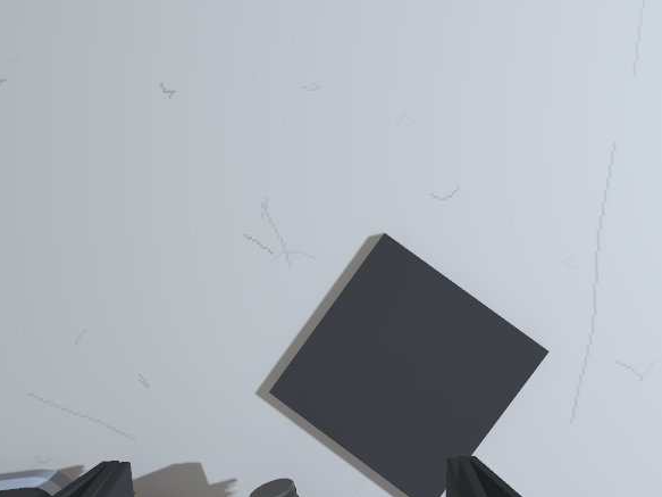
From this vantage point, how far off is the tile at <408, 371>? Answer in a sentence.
The depth is 13.9 centimeters.
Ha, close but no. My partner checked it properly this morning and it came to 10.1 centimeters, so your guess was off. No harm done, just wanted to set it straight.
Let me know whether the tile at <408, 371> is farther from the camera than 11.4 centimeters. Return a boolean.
False
